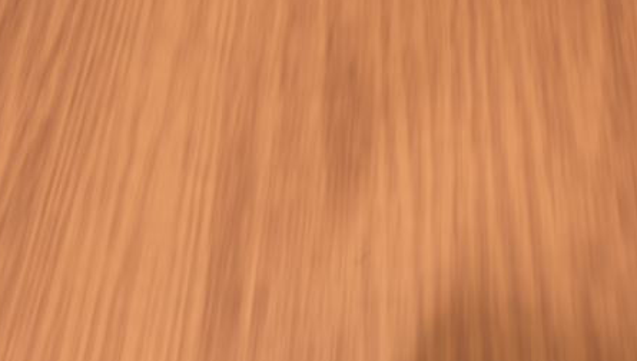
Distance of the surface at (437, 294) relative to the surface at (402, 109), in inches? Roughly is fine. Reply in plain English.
roughly 2 inches
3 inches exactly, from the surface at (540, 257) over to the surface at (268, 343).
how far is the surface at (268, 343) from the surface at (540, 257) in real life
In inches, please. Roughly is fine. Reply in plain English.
No need to estimate: it's 3 inches.
